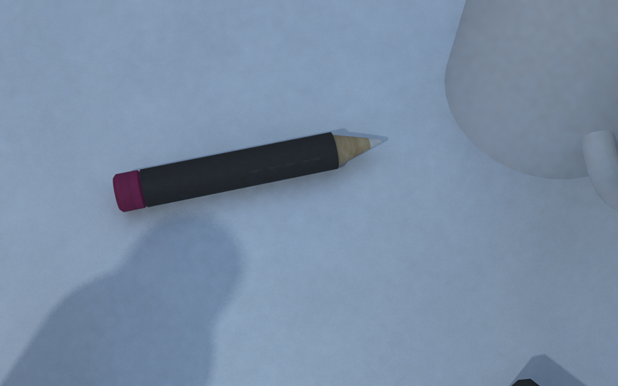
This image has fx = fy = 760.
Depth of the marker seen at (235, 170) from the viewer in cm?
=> I'd estimate 25.2 centimetres.
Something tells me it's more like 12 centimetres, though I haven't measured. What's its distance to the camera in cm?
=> Depth: 25.2 centimetres.
